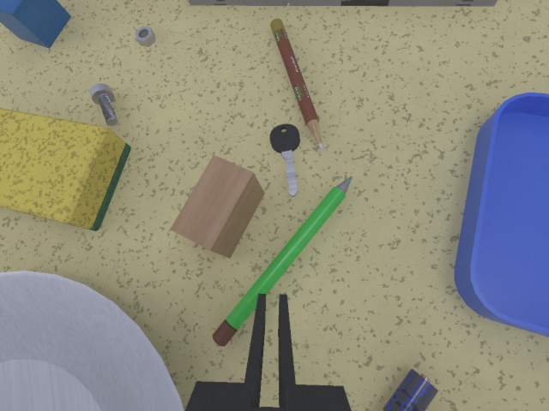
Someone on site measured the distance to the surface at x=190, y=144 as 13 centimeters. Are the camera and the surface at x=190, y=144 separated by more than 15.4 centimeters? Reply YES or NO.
NO

